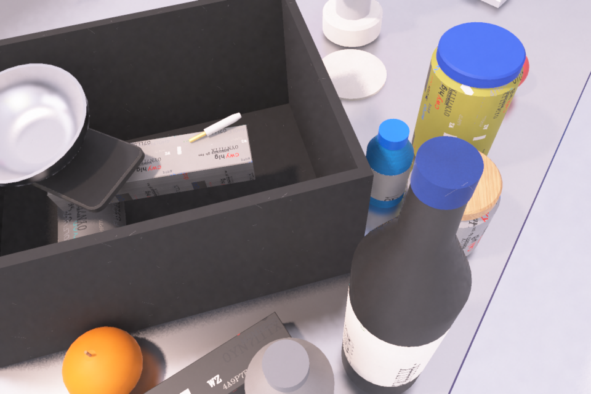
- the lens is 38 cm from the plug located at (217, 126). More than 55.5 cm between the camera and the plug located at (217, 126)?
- No.
